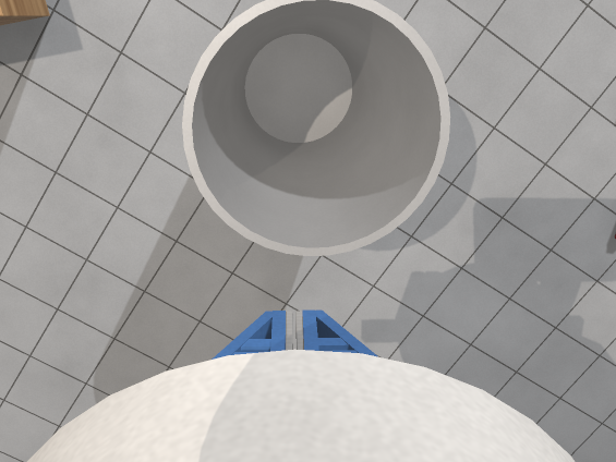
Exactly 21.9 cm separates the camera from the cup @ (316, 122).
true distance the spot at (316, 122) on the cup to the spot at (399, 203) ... 8 cm.
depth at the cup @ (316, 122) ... 21.9 cm.
